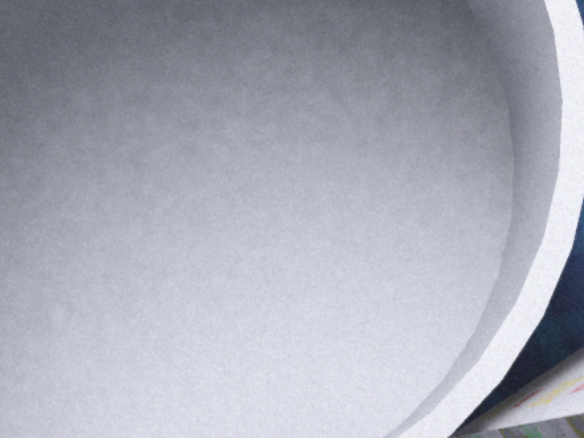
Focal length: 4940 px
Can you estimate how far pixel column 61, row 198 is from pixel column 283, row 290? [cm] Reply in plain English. I get 2.9 centimetres.
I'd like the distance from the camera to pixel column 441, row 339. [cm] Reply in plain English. Roughly 59 centimetres from the viewpoint.
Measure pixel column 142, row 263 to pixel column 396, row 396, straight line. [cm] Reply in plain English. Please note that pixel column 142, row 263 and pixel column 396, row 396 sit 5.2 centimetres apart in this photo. I'll go with the given 5.2 centimetres.
